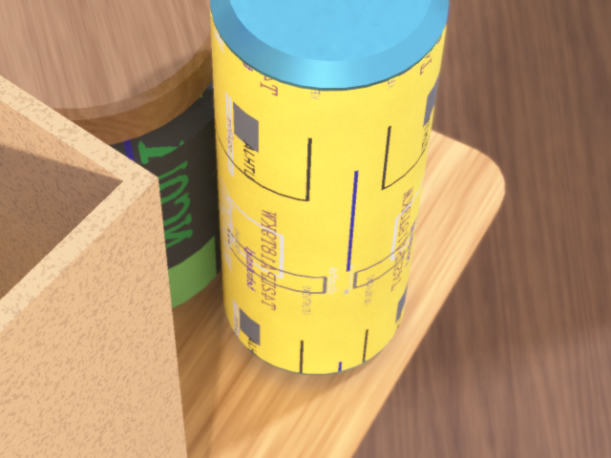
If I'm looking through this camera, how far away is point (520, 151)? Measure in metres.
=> 1.408 m
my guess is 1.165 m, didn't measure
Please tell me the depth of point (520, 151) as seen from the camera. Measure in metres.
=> 1.408 m
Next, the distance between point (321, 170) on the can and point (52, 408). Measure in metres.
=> 0.1 m
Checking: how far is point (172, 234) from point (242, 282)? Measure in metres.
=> 0.023 m
